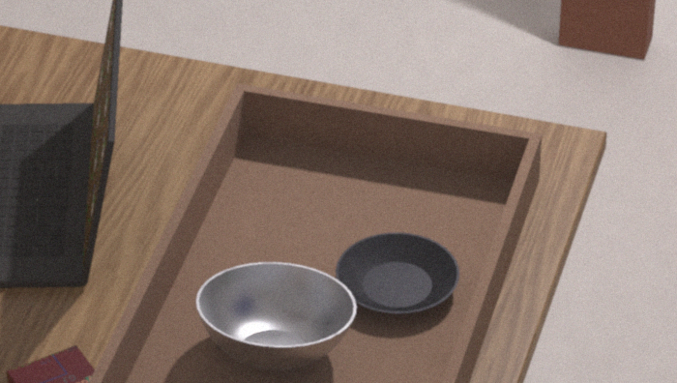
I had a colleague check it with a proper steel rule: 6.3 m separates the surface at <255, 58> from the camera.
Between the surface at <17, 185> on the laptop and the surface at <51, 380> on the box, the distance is 0.46 m.
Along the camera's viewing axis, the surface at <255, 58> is 6.3 m out.
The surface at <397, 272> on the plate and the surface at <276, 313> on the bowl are 0.21 m apart.
